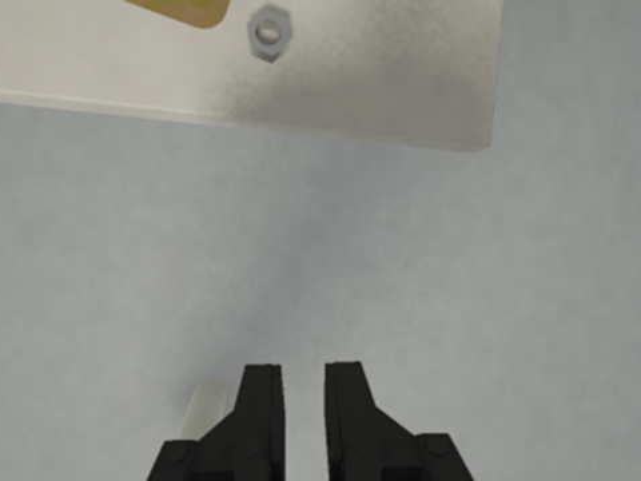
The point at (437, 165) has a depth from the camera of 129.1 centimetres.
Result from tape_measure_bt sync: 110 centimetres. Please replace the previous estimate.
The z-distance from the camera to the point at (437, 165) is 110 centimetres.
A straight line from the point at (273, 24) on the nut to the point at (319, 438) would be 101.4 centimetres long.
